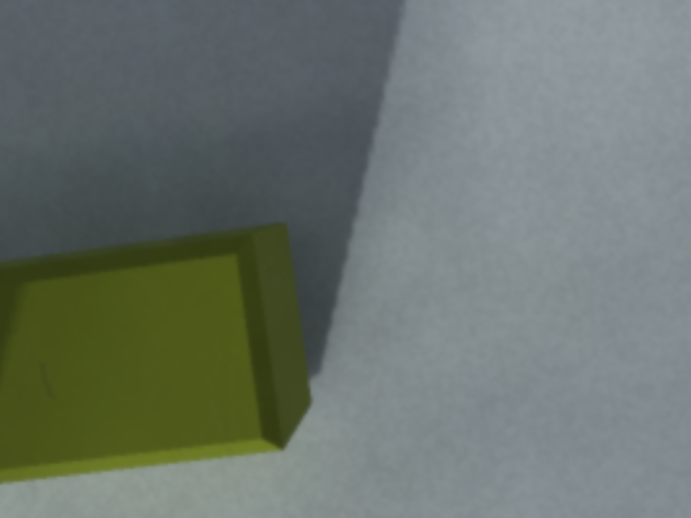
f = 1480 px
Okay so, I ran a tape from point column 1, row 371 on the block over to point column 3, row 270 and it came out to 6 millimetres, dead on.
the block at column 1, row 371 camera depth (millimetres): 87
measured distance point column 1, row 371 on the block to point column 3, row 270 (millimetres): 6
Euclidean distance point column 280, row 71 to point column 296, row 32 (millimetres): 3
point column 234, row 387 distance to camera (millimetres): 86
